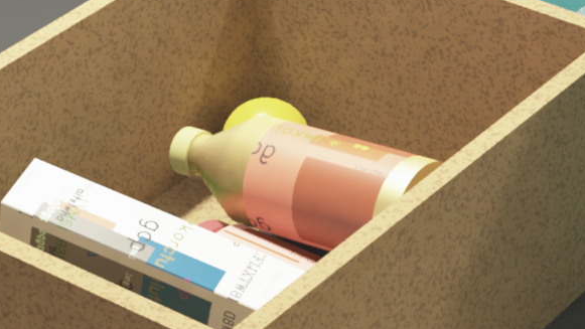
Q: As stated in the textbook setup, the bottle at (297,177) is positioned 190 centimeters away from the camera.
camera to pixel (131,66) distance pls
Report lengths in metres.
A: Depth: 2.09 metres.
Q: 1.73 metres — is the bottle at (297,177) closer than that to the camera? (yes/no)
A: no
